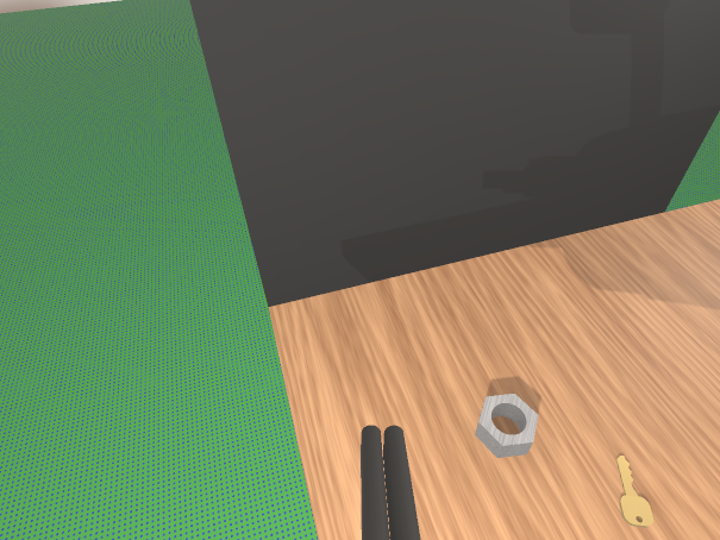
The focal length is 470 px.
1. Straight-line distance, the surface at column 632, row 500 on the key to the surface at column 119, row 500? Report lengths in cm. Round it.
112
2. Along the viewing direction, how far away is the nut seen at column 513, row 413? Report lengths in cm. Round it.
36
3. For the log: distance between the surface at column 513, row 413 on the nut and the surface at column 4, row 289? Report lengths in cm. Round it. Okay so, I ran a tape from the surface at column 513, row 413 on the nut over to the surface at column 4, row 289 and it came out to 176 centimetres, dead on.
176
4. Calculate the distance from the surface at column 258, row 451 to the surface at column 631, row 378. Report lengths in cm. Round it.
96
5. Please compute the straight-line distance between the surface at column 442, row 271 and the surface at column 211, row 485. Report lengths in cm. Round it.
90
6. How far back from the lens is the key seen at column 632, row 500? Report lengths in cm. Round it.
32
